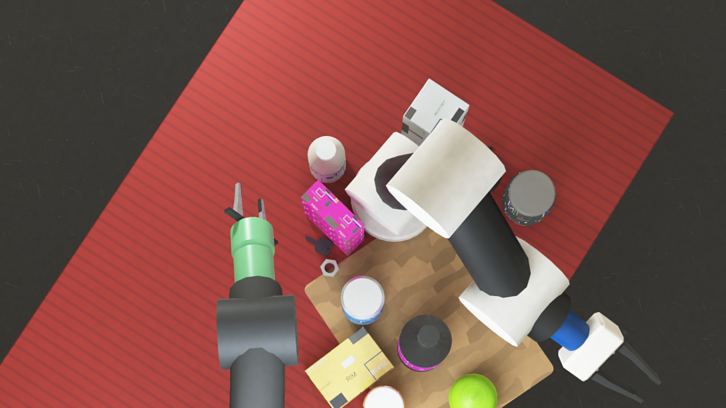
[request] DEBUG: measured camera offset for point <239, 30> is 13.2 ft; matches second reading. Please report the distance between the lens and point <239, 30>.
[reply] 13.2 ft
